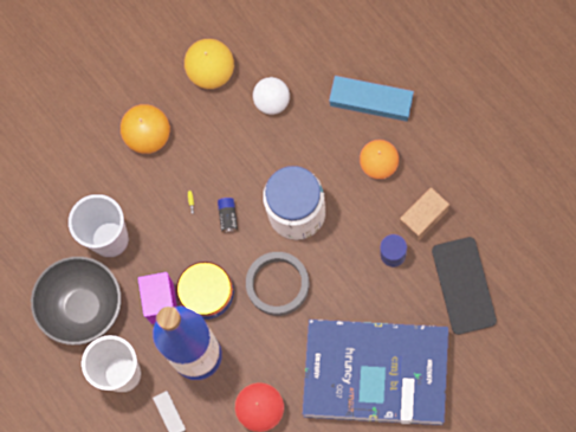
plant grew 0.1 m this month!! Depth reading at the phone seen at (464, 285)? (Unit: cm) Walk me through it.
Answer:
Physical size: about 6.8 cm
Endpoints: (443, 291), (485, 280)
Size in pixels = sqrt((485 - 443)^2 + (291 - 280)^2) = 43 px
Focal length: about 1380 px
Depth = focal length * physical size / size in pixels = 1380 * 6.8 / 43 = 218.2 cm
